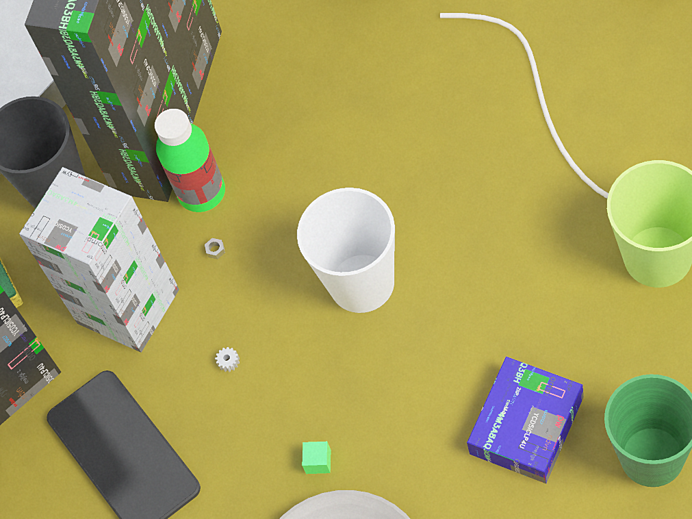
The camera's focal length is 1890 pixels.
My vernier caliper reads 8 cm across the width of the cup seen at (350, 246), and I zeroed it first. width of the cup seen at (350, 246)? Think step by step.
Physical size ≈ 8.0 cm (as stated)
Answer: 8.0 cm
